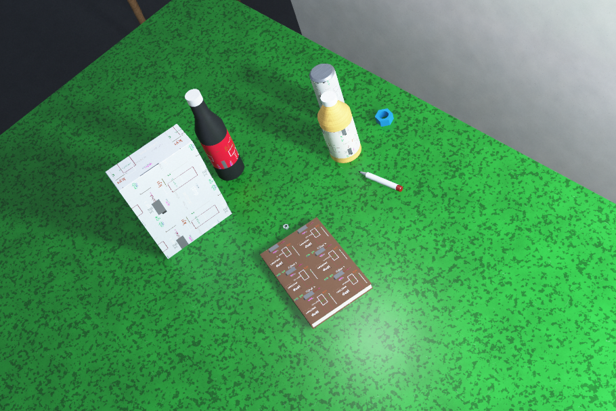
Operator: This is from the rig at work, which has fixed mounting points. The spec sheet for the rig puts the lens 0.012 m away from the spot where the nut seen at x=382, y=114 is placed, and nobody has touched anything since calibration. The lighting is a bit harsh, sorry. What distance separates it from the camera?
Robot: It looks closer to 1.65 m, so I'd double-check that 0.012 m.
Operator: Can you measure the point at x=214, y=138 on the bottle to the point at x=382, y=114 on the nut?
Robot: 0.36 m.
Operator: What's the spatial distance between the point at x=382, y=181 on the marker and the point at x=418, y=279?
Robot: 0.23 m.
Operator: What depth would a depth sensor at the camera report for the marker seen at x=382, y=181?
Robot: 1.55 m.
